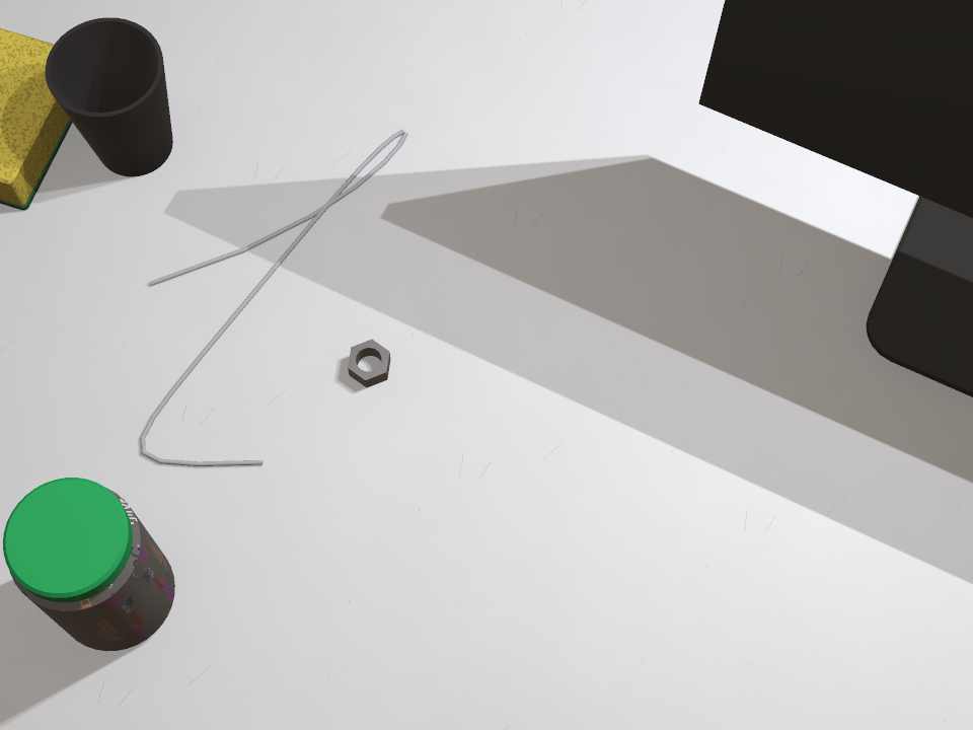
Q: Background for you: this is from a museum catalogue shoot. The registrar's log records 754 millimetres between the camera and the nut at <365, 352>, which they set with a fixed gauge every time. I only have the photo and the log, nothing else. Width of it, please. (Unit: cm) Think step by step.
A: Depth = 75.4 cm (as stated)
Edge pixels: (348, 360), (389, 366)
Apparent size = sqrt((389 - 348)^2 + (366 - 360)^2) = 41 px
Focal length: about 1500 px
Actual size = depth * apparent size / focal length = 75.4 * 41 / 1500 = 2.1 cm
